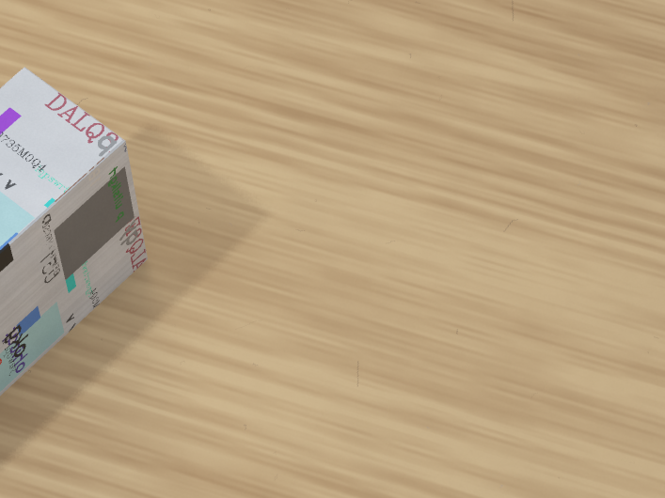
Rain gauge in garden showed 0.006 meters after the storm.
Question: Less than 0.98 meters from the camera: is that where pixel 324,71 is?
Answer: no

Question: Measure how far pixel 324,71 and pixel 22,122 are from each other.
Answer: approx. 0.18 meters

